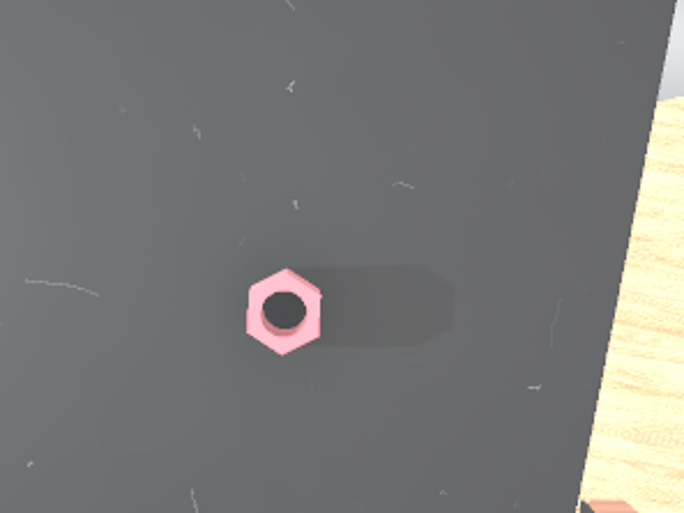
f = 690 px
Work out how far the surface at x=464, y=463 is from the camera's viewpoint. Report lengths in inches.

The camera is 10.7 in from the surface at x=464, y=463.

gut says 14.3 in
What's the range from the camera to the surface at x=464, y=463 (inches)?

I'd say 10.7 in.

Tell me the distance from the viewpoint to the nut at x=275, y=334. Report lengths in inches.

The nut at x=275, y=334 sits about 9.9 in away.

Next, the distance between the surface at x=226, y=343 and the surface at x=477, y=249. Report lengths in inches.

Around 4 in.

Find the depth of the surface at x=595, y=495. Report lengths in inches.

47.4 in, roughly.

